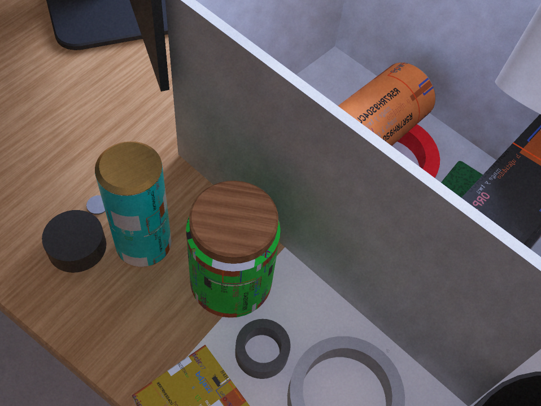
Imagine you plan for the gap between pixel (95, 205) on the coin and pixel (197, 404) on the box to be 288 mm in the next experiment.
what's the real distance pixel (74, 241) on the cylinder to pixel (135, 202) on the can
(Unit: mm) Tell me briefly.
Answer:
Estimated: 117 mm.
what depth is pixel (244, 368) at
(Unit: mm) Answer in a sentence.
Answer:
It's roughly 552 mm from the lens.
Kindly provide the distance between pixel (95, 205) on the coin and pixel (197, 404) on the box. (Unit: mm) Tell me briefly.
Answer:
Straight line: 233 mm.
